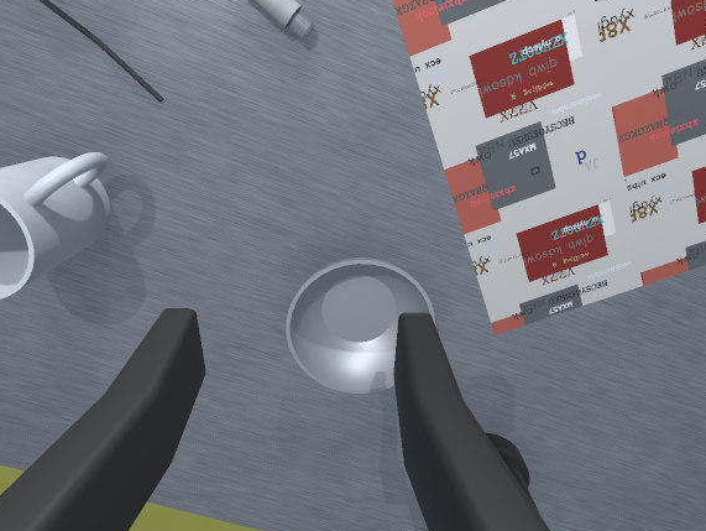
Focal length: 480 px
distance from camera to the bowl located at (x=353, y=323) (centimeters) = 40
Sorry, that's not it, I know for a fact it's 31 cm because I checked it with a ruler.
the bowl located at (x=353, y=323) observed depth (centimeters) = 31
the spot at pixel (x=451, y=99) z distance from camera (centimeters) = 27
